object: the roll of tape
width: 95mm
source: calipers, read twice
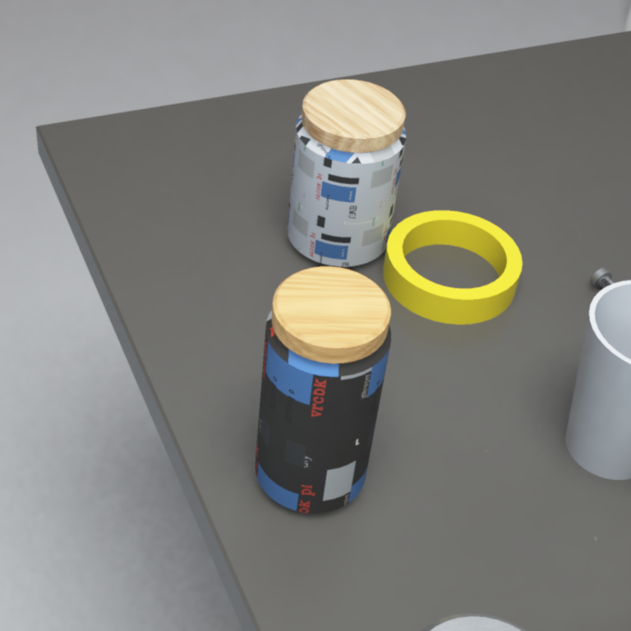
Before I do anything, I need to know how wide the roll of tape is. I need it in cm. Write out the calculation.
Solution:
Real size = 9.5 cm (as stated)
Answer: 9.5 cm
